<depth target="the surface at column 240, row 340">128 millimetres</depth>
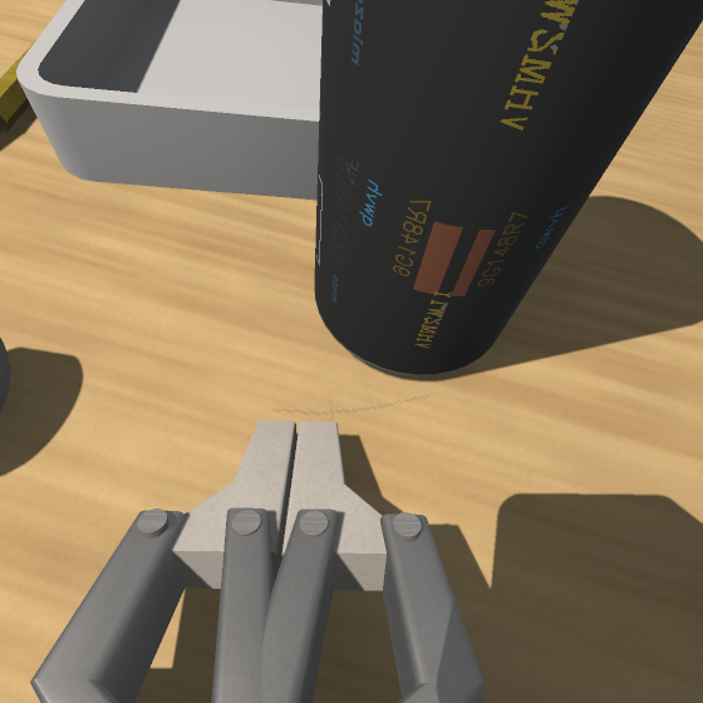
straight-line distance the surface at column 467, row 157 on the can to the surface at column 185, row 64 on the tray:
175 millimetres.
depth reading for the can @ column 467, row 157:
67 millimetres.
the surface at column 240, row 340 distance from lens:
128 millimetres.
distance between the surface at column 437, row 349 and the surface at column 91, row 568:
88 millimetres.
